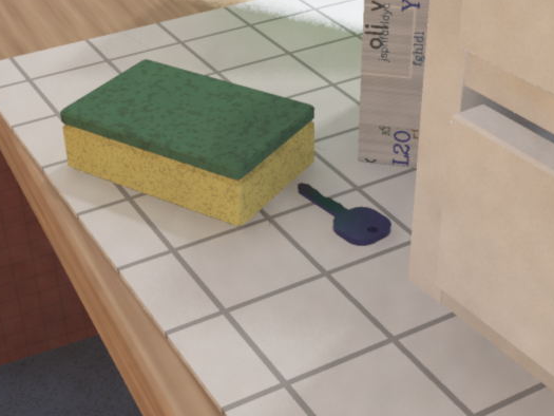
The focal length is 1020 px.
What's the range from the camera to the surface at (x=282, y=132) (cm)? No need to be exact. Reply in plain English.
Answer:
I'd say 39 cm.
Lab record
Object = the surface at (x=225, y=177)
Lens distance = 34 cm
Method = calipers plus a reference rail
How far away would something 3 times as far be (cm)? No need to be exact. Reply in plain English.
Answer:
That would be 102 cm.
